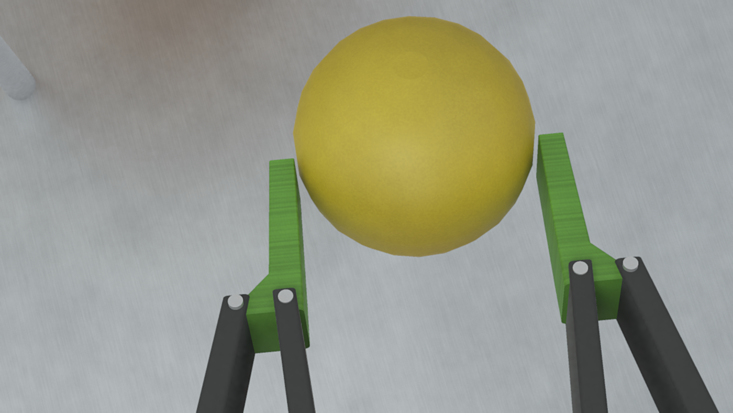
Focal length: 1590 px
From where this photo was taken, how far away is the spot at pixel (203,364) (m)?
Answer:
1.39 meters.
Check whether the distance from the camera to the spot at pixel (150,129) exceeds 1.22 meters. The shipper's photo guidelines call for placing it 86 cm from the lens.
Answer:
Yes.
